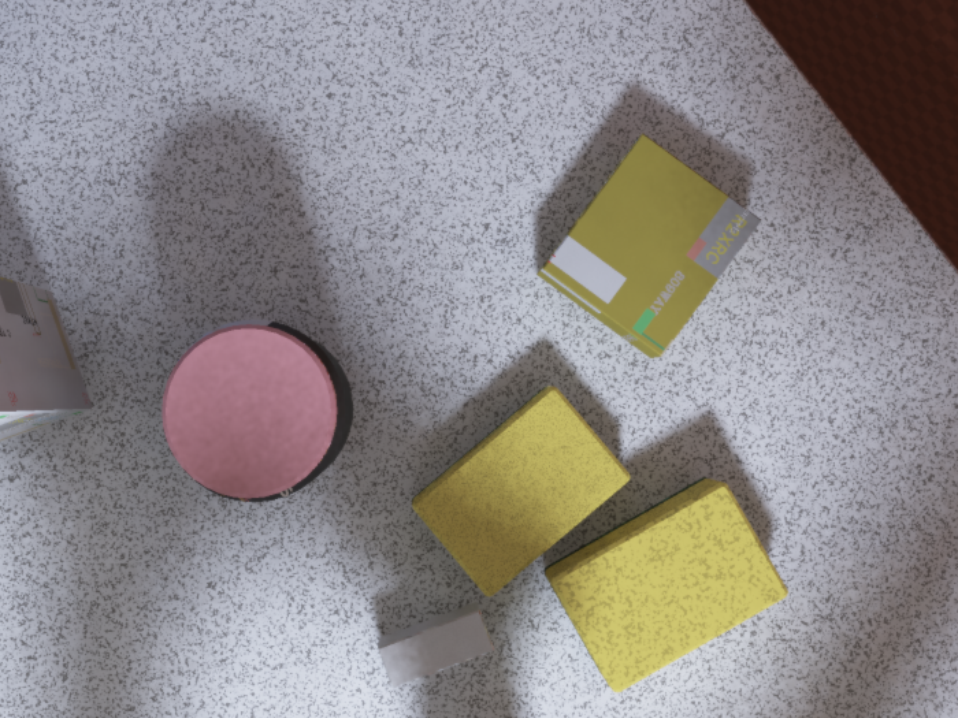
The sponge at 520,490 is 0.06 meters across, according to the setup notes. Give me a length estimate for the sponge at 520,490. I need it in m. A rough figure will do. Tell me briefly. The overall length of the sponge at 520,490 works out to 0.09 meters.
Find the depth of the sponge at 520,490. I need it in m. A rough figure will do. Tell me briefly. Relative to the camera, the sponge at 520,490 sits at a depth of 0.59 meters.
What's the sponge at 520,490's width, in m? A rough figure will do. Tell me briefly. The sponge at 520,490 measures 0.06 meters across.
